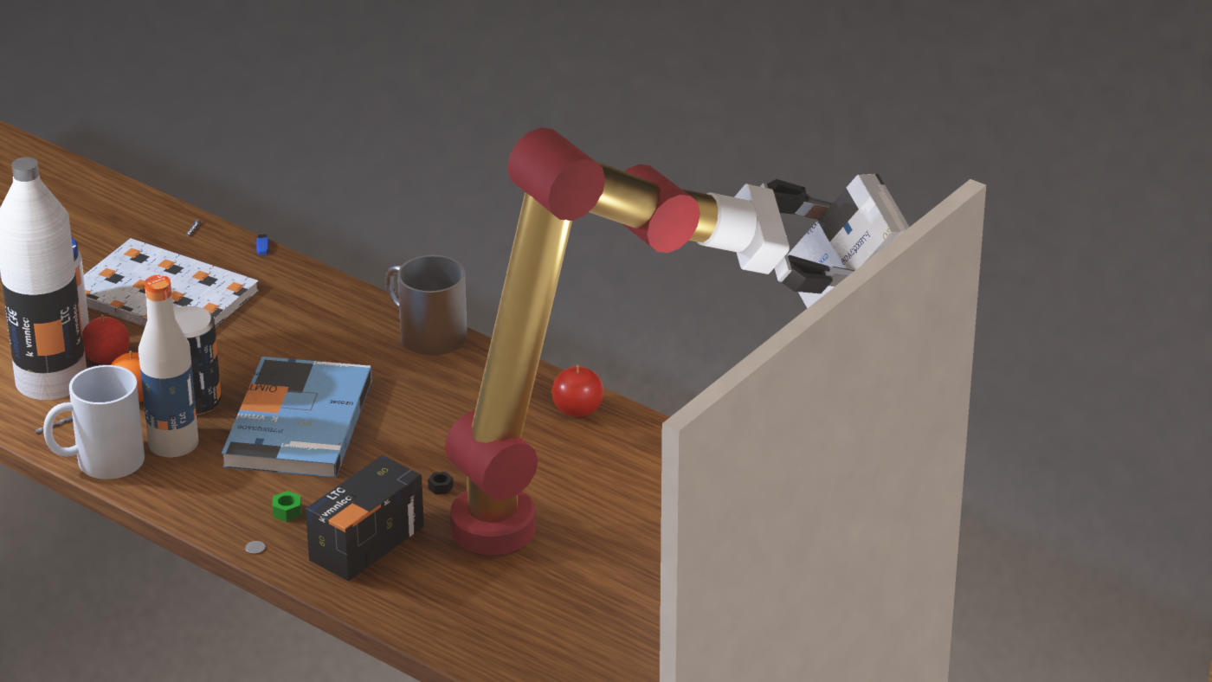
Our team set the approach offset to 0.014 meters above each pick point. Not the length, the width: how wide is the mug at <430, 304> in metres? Around 0.09 meters across.
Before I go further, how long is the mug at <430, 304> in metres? It comes to about 0.13 meters.
